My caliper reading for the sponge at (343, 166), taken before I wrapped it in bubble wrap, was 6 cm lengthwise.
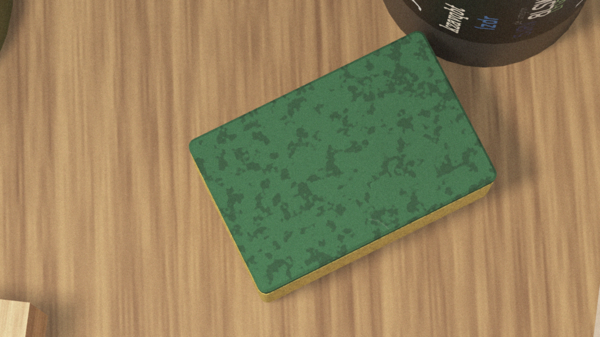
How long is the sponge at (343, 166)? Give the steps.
True span: about 6.0 cm, as given
No estimate is needed, so the answer is 6.0 cm.
